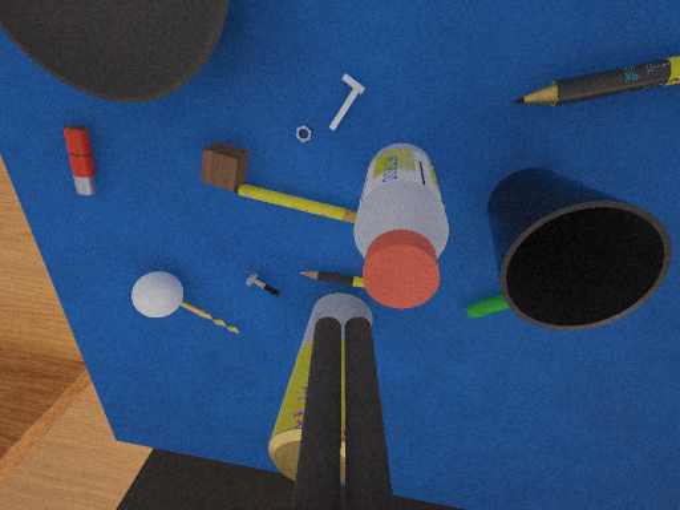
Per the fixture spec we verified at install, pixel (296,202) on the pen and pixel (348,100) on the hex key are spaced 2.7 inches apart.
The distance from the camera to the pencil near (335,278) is 10 inches.
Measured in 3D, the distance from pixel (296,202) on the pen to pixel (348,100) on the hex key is 2.7 inches.
